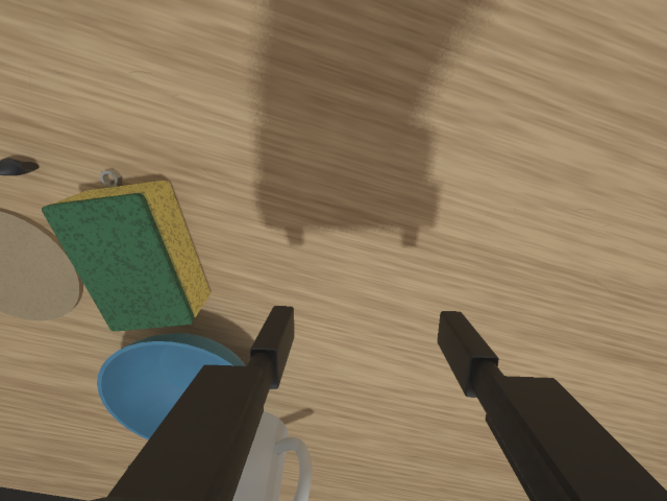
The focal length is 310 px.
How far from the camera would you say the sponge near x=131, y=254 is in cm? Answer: Along the camera's viewing axis, the sponge near x=131, y=254 is 17.5 cm out.
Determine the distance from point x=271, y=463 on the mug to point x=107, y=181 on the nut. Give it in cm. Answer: The 3D distance between point x=271, y=463 on the mug and point x=107, y=181 on the nut comes to 24.5 cm.
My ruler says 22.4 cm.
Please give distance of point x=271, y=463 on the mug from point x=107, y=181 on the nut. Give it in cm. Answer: The Euclidean distance from point x=271, y=463 on the mug to point x=107, y=181 on the nut measures 22.4 cm.
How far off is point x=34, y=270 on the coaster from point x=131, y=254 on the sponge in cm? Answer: The segment joining point x=131, y=254 on the sponge and point x=34, y=270 on the coaster has a length of 9.6 cm.
